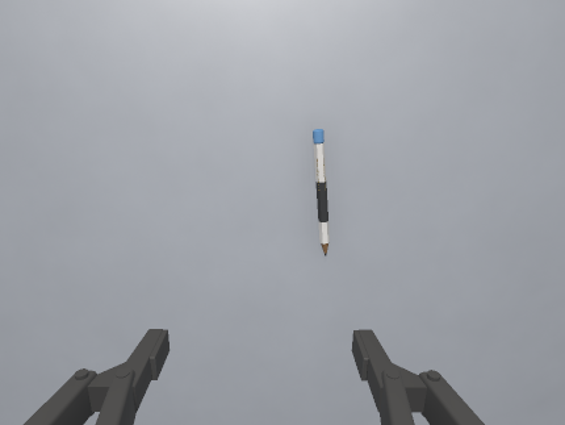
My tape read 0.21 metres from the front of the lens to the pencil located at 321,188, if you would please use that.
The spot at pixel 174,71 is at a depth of 0.19 metres.
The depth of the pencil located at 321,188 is 0.21 metres.
